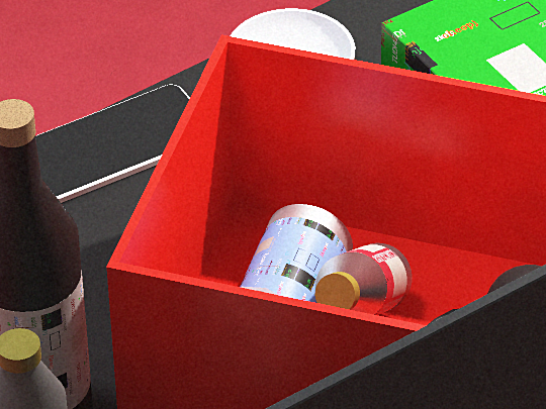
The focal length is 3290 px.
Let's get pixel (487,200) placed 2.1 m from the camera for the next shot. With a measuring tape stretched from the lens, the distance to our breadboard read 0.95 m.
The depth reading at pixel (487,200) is 2.49 m.
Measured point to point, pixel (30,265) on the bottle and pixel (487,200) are 0.4 m apart.
